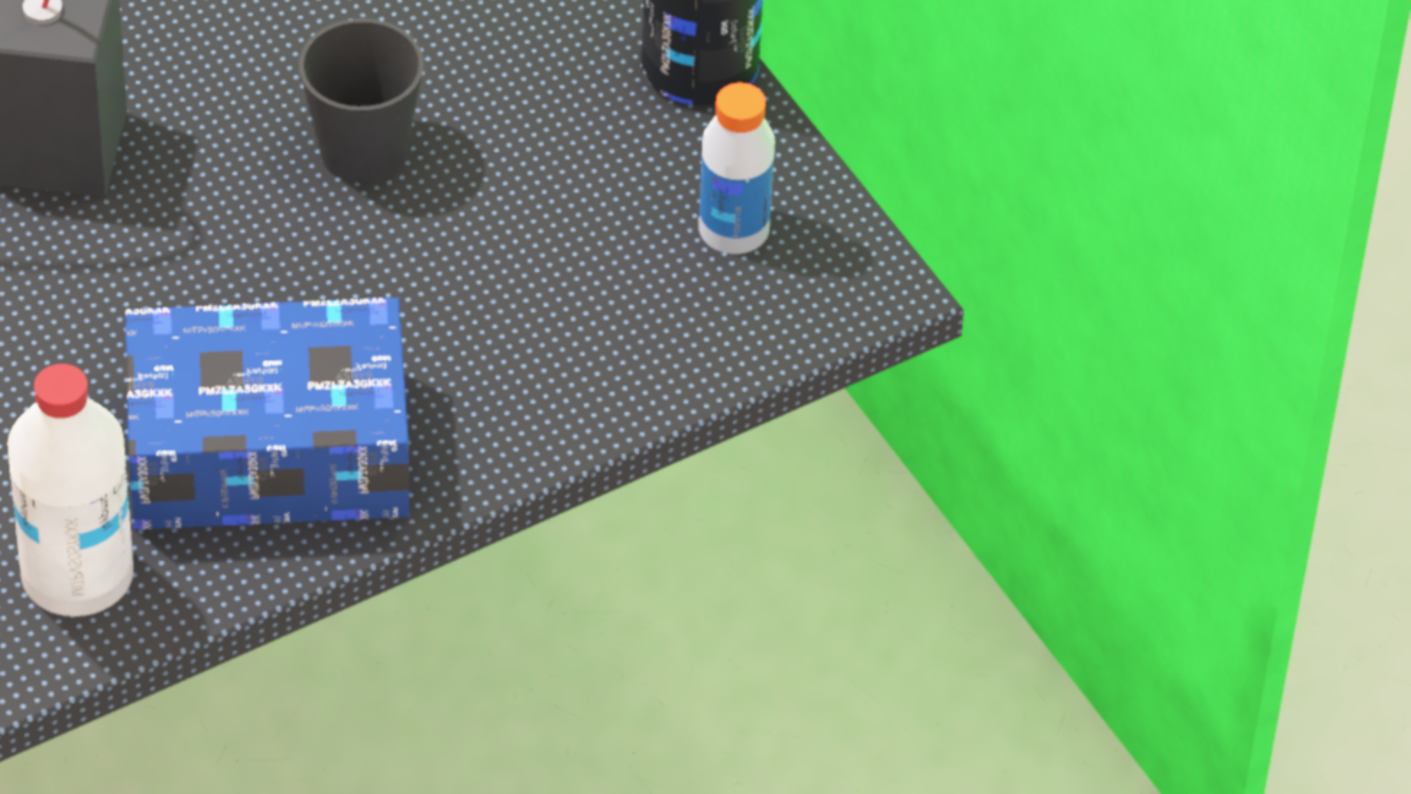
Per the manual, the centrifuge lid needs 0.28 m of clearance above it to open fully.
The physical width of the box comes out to 0.17 m.
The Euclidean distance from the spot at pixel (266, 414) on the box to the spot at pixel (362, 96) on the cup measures 0.31 m.
